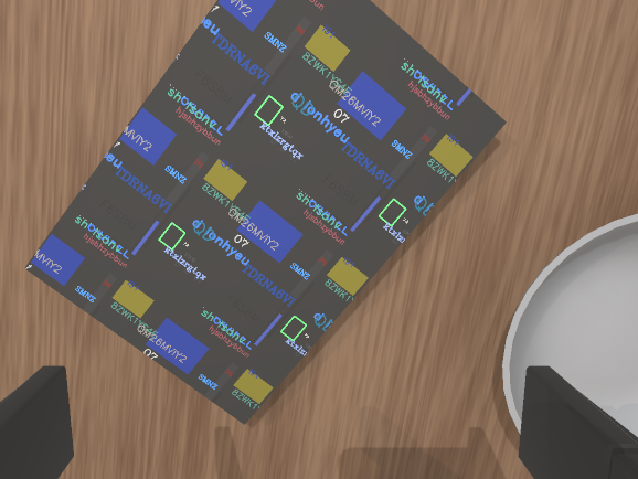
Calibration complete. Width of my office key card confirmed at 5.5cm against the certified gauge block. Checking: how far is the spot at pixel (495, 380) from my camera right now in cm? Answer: 25.3
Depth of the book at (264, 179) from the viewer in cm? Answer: 21.1
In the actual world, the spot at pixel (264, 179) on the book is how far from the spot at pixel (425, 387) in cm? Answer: 13.2
